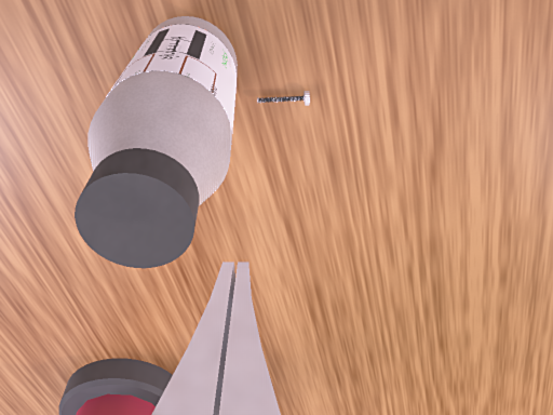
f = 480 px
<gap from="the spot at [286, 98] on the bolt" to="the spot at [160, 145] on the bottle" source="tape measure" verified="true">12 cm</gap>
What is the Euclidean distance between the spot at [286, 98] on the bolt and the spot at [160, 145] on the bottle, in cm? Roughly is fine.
12

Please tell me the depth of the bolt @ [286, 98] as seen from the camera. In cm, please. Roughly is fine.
24

